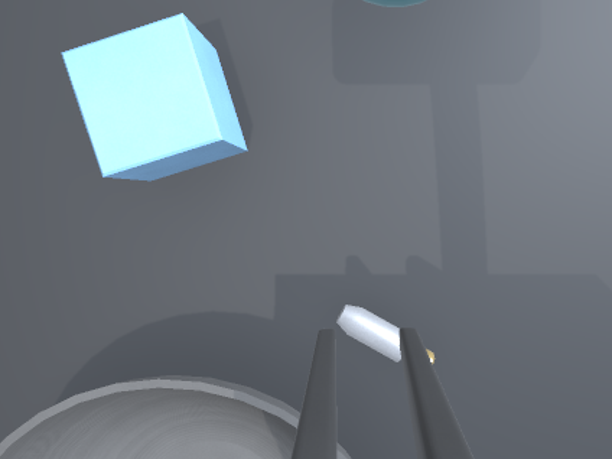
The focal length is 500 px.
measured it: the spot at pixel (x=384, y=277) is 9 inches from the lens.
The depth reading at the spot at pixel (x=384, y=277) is 9 inches.
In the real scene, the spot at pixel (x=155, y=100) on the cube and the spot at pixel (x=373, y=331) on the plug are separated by 5 inches, point to point.
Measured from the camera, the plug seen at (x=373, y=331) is 8.5 inches away.
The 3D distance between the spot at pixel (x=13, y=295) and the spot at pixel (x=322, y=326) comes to 5.7 inches.
